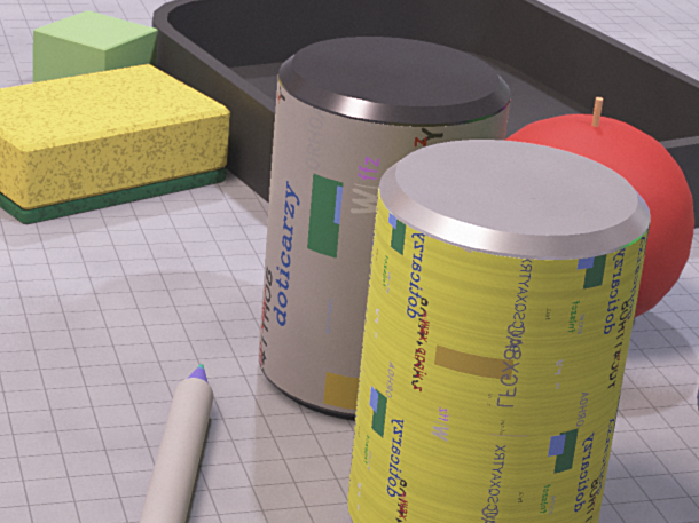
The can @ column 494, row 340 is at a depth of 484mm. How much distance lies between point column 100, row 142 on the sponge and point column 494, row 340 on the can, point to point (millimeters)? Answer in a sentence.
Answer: I get 303mm.
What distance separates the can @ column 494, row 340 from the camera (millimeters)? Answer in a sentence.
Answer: It's 484mm away.
